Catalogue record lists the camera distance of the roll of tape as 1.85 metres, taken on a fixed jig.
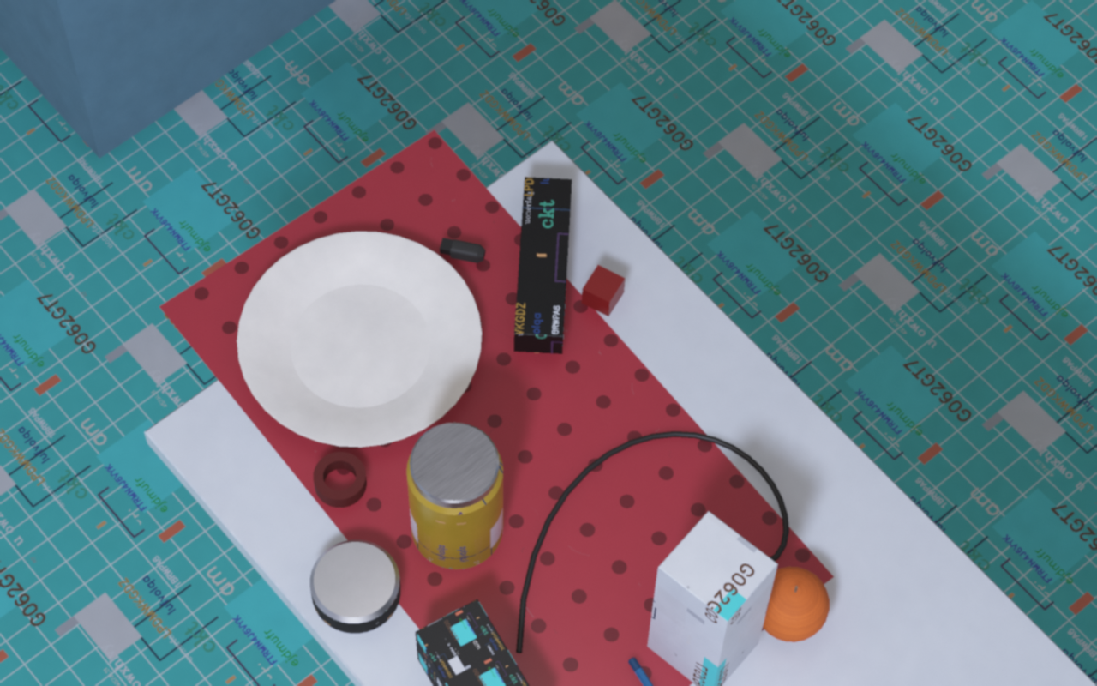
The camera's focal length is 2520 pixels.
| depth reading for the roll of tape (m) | 1.85 |
